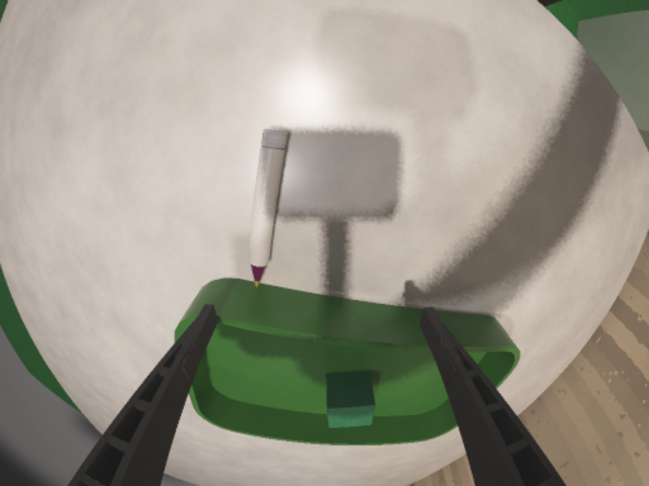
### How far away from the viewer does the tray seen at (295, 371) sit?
201 millimeters

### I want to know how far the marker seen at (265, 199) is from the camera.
129 millimeters

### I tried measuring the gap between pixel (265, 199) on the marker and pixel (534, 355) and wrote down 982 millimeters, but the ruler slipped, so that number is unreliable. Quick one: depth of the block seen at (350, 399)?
175 millimeters

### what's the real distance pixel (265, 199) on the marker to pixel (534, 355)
347 millimeters

